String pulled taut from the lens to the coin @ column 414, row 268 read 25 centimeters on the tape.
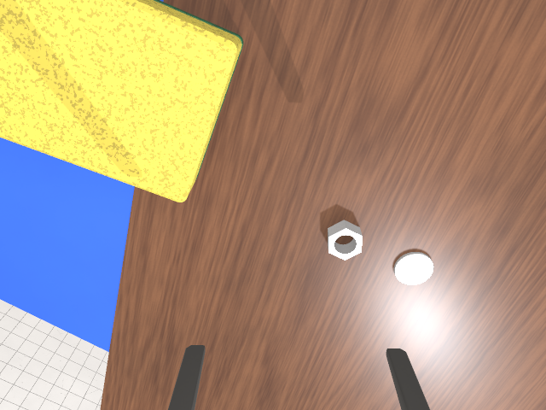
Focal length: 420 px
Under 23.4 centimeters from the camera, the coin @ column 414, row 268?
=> No.
